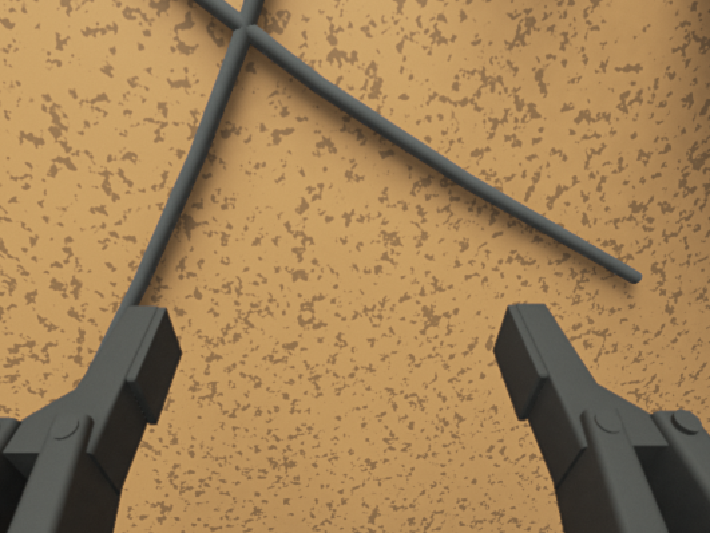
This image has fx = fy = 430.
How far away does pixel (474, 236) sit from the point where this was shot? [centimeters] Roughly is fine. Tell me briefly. The depth is 18 cm.
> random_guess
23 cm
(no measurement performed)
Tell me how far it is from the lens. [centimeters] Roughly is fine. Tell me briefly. Close to 18 cm.
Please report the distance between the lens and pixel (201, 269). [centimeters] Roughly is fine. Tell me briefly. 16 cm, roughly.
